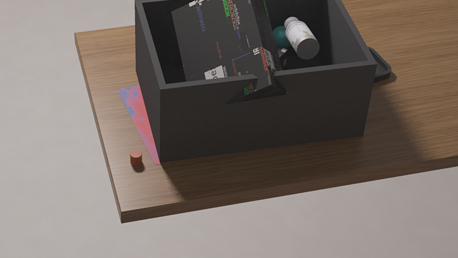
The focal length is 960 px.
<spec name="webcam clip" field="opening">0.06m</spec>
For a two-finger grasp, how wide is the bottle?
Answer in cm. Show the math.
Distance ≈ 174.3 cm
Endpoints: (291, 44), (310, 31)
Span in pixels = √((310 - 291)² + (44 - 31)²) = 23 px
True span = distance × span in pixels / focal length = 174.3 × 23 / 960 = 4.2 cm
